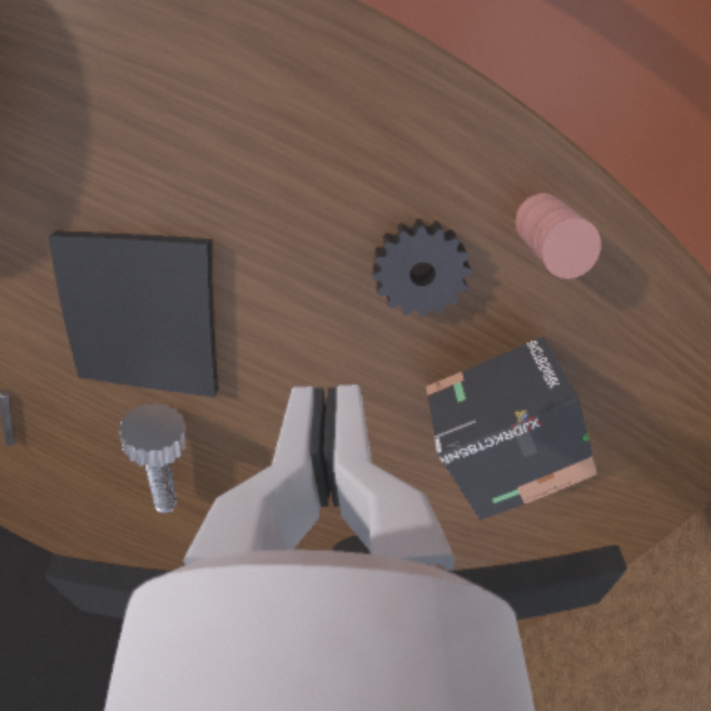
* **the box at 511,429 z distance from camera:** 18.9cm
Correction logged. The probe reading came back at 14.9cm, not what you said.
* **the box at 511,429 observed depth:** 14.9cm
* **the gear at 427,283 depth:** 15.4cm
